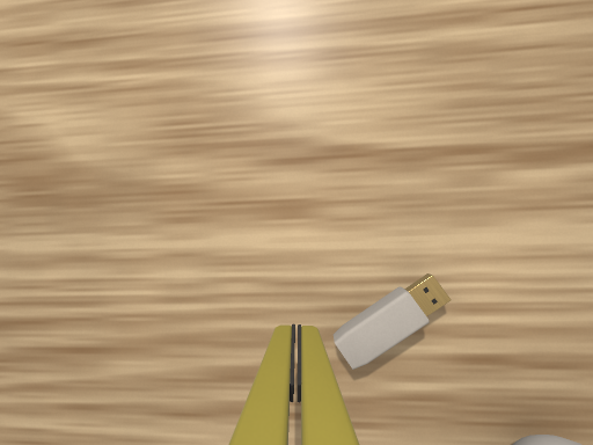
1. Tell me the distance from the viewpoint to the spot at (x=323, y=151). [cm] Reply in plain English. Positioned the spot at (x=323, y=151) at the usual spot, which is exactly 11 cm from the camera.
The camera is 11 cm from the spot at (x=323, y=151).
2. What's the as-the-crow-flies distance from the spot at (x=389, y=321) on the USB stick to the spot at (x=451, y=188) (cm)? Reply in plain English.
I get 6.1 cm.
